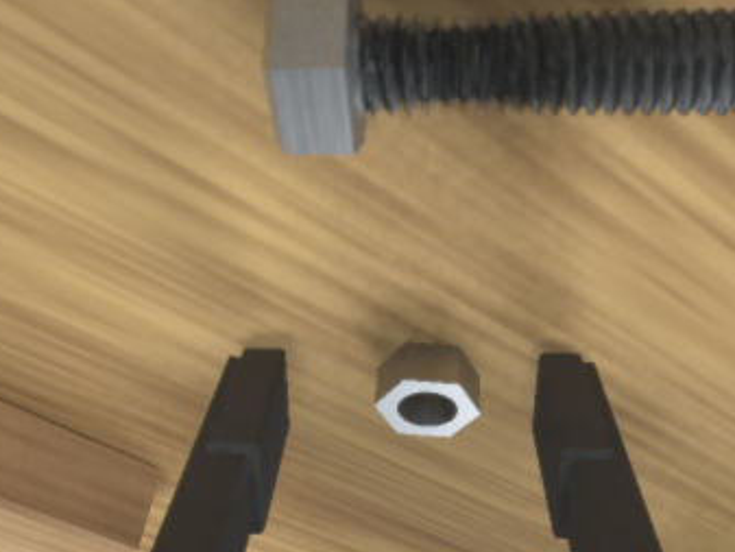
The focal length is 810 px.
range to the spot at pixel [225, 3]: 9.8cm
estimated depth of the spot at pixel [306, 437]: 16.6cm
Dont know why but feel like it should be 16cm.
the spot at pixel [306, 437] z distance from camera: 16.6cm
